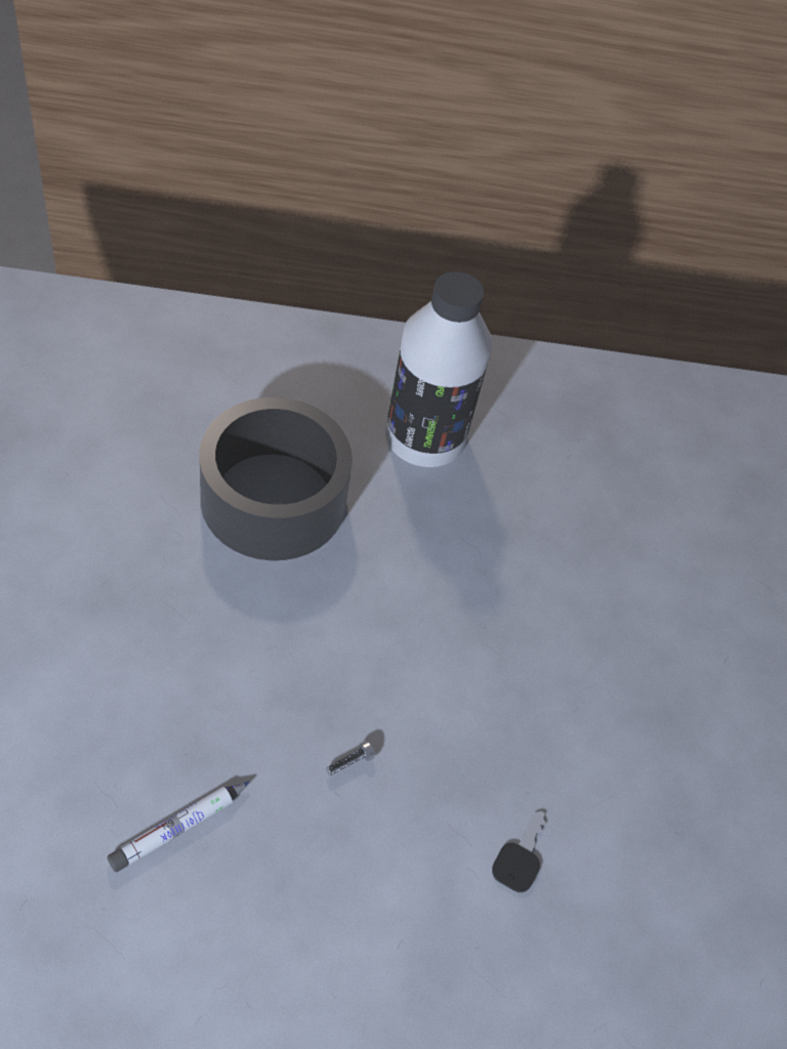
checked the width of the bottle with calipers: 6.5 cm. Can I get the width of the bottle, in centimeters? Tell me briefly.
I'll go with the given 6.5 cm.

